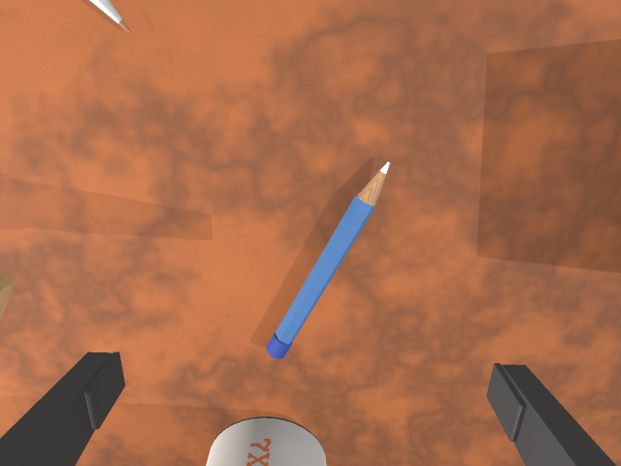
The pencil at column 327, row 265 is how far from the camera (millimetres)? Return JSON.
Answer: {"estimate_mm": 177}
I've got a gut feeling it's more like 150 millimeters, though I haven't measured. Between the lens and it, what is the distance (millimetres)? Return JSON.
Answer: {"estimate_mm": 177}
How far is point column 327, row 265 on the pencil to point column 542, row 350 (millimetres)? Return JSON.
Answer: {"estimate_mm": 122}
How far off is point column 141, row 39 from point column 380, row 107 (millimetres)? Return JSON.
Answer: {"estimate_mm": 96}
